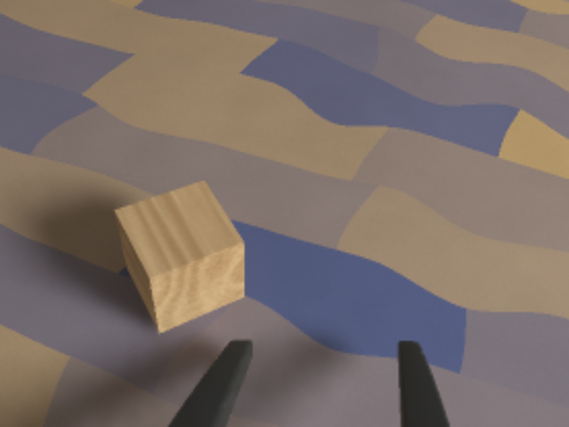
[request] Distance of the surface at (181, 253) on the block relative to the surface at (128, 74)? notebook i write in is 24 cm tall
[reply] Roughly 10.2 cm.
